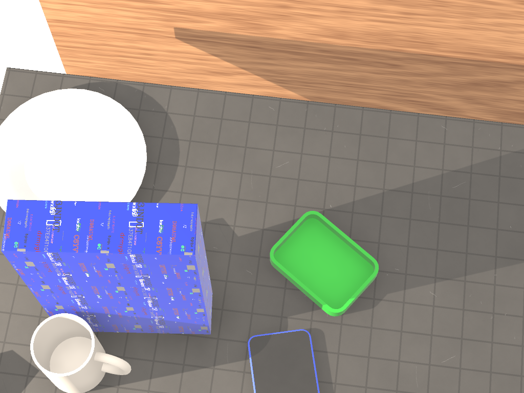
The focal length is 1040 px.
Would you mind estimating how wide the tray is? My estimate is 11.6 centimetres.
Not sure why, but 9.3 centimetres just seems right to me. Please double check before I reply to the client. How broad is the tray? Close to 11.6 centimetres.
